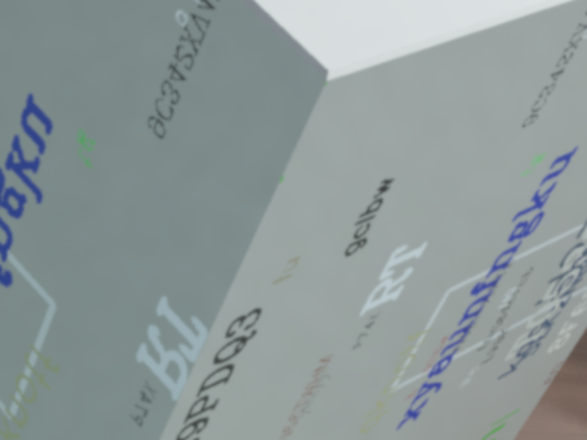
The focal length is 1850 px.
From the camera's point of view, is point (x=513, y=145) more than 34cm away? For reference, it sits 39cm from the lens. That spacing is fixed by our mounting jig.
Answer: Yes.
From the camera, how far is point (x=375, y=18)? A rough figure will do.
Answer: 33cm.
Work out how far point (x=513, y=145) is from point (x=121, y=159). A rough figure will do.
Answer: 9cm.
